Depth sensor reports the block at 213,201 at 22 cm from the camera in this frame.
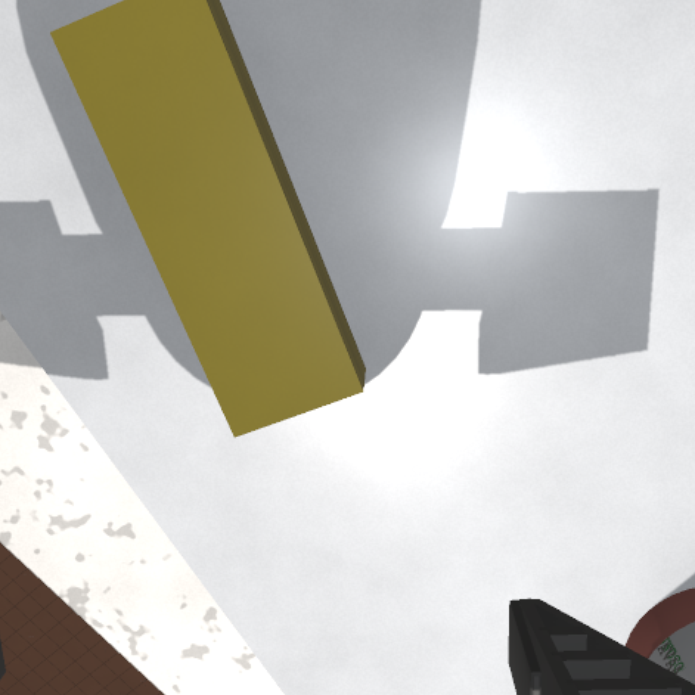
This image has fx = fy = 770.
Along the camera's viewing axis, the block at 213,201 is 22 cm out.
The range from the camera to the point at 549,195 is 24 cm.
